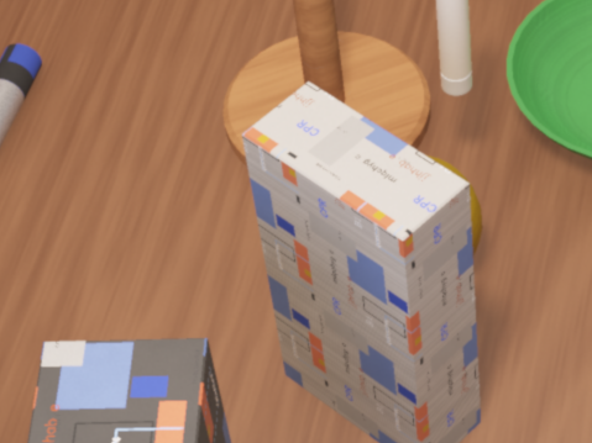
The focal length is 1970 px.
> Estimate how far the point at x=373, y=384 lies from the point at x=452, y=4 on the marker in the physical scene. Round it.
approx. 7 inches
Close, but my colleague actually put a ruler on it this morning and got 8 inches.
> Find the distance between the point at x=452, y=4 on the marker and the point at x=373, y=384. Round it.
8 inches
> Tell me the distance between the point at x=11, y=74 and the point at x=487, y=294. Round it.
approx. 13 inches
